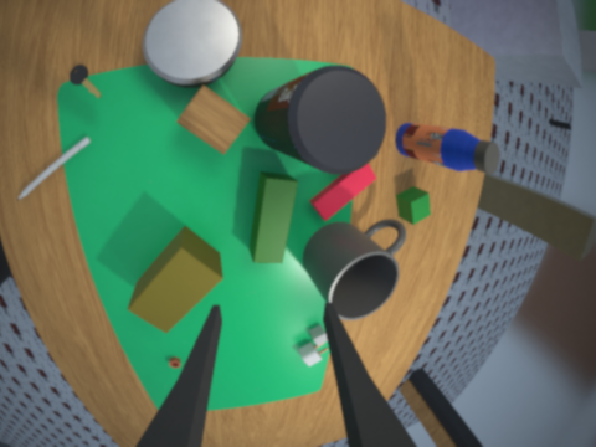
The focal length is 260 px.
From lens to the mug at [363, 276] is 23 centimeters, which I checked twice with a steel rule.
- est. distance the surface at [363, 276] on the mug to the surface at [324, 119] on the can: 16.5 centimeters
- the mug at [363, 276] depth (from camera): 23 centimeters
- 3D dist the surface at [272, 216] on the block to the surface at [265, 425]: 35.9 centimeters
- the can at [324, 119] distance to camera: 9.8 centimeters
